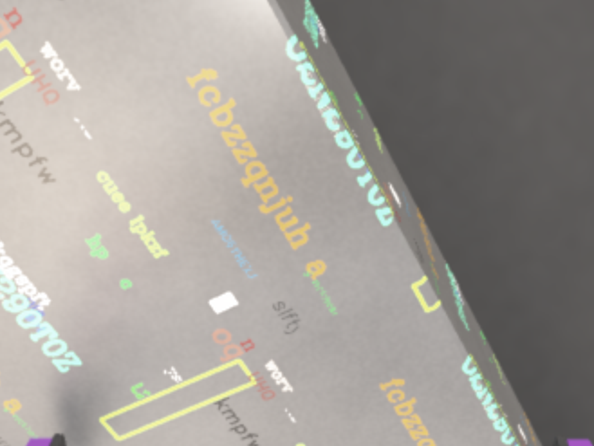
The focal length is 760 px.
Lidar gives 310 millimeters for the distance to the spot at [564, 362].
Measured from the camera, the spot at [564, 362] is 310 millimeters away.
